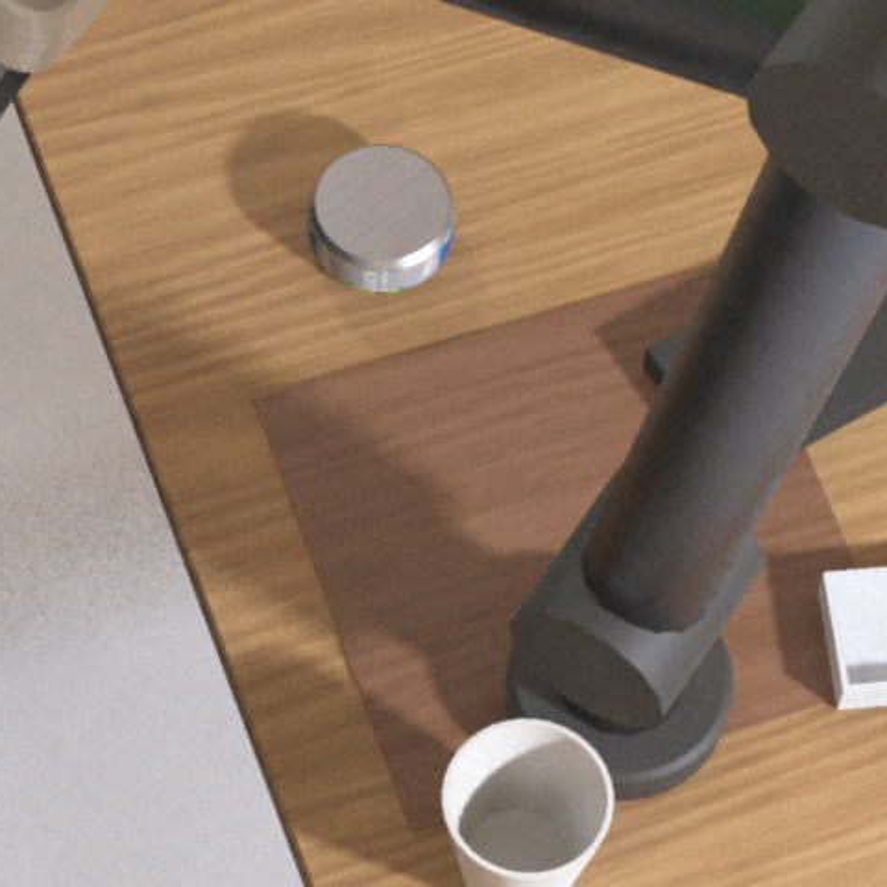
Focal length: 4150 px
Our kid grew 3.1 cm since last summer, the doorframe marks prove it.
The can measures 8 cm across.
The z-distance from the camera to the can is 240 cm.
